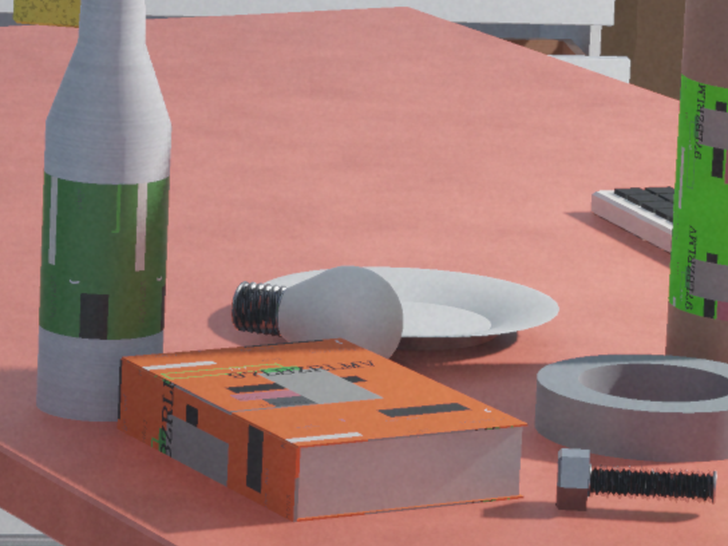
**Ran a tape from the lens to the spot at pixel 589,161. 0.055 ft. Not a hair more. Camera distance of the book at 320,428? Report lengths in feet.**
7.8 ft, roughly.

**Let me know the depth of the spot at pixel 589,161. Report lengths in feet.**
About 10.4 ft, going by the photo. Is 0.055 ft a typo?

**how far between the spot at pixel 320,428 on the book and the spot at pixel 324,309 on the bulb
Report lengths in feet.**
Estimated: 0.7 ft.

